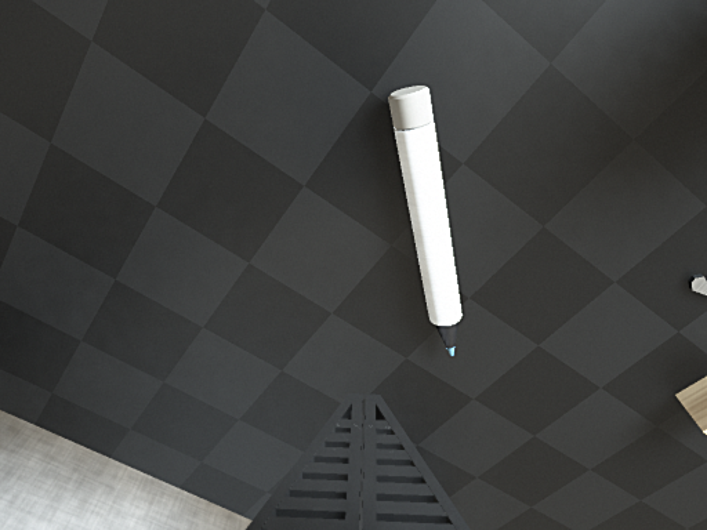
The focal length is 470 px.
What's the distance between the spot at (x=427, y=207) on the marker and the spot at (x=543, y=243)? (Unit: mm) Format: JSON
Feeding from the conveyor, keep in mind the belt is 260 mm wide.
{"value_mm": 62}

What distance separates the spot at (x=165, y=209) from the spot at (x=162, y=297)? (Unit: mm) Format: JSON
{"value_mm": 49}

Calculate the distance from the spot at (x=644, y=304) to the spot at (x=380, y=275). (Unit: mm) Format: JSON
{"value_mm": 127}

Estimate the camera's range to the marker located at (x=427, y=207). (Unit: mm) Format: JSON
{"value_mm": 189}

